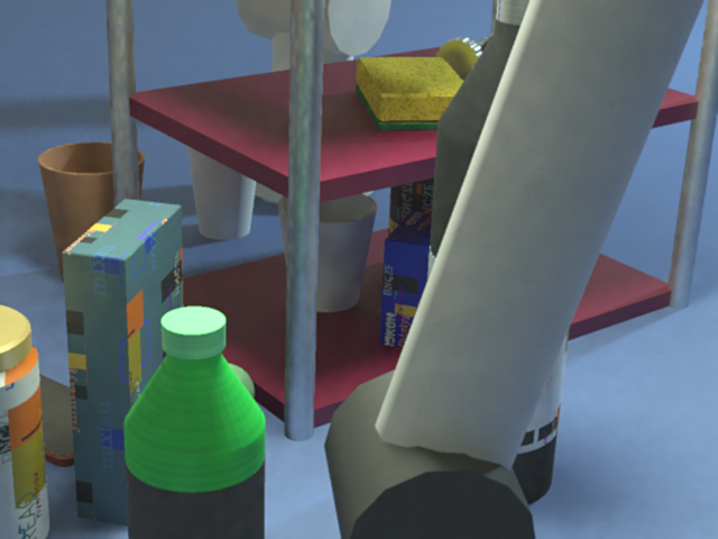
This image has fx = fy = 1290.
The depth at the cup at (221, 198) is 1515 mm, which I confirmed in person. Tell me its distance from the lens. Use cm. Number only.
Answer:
151.5
